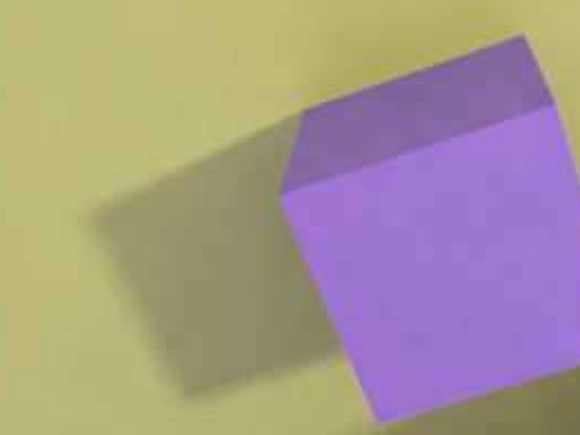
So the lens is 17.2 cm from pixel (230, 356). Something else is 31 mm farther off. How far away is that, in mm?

203 mm.

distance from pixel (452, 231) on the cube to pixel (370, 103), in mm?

29 mm.

